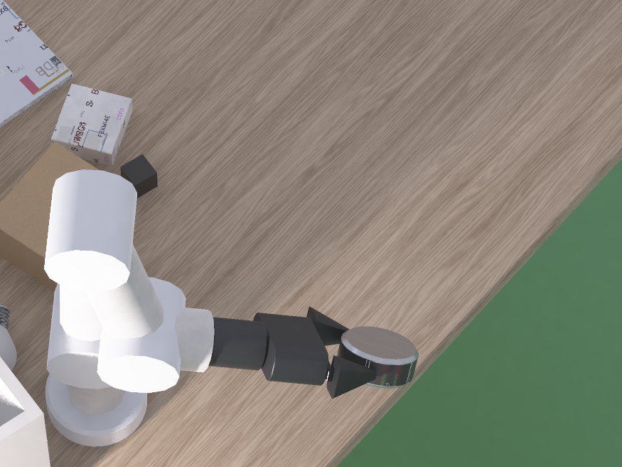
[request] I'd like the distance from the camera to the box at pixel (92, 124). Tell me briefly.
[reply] 3.58 metres or so.
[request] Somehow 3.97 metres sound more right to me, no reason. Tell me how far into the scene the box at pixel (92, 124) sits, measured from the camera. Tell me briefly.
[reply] Maybe 3.58 metres.
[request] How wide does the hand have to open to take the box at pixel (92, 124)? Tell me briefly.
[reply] roughly 0.08 metres
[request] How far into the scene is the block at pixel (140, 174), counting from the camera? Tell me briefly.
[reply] 3.54 metres or so.
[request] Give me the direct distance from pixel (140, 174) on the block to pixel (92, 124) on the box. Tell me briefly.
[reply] Roughly 0.09 metres.
